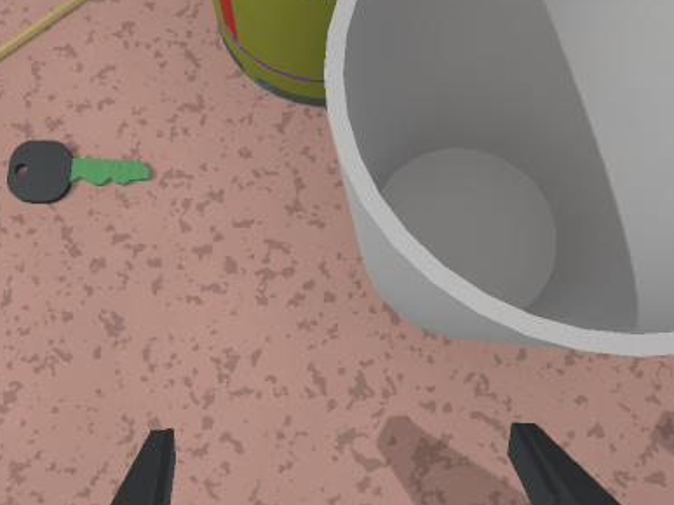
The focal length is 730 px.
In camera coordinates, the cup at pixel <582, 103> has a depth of 0.185 m.
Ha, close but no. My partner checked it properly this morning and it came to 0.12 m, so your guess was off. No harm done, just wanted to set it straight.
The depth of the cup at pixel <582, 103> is 0.12 m.
